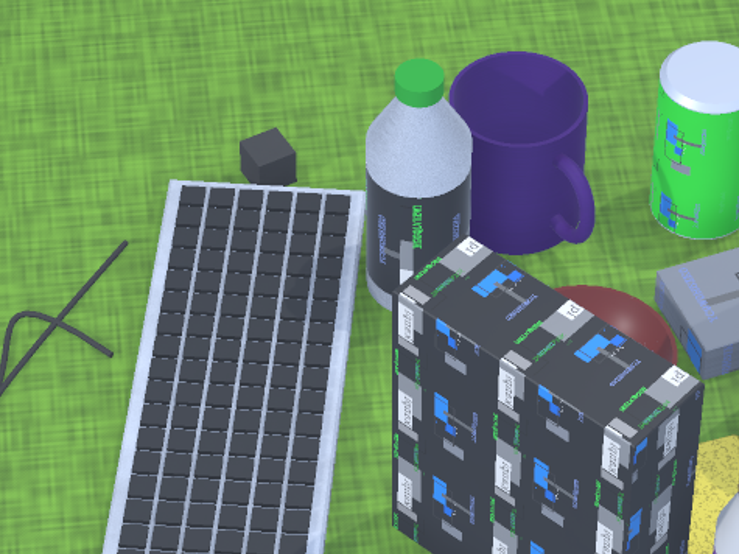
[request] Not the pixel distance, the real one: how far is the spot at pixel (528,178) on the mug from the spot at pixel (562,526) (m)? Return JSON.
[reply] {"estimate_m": 0.31}
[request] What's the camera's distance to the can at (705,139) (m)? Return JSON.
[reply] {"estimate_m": 2.1}
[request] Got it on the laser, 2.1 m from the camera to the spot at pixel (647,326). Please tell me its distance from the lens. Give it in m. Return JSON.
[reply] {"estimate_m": 2.1}
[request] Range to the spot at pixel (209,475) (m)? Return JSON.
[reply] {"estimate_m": 2.03}
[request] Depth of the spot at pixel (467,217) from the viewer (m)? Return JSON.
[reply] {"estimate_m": 2.1}
